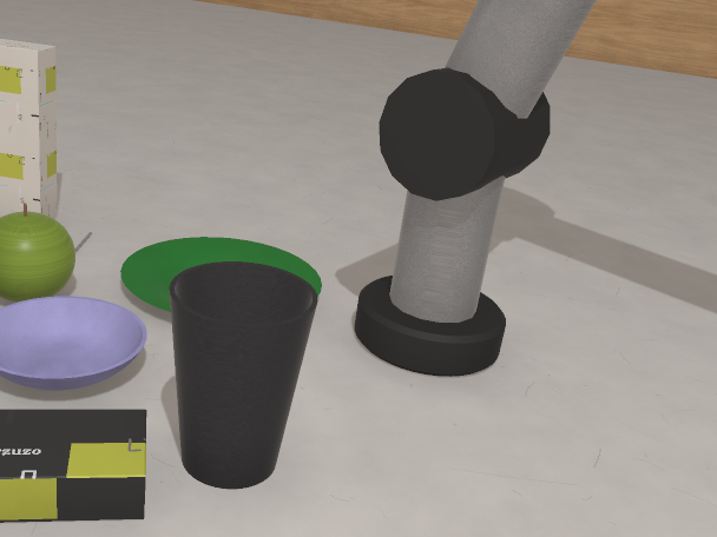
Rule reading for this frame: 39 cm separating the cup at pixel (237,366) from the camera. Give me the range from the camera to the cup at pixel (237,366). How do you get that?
Depth ≈ 39.0 cm (your figure)
So the depth is 39.0 cm.
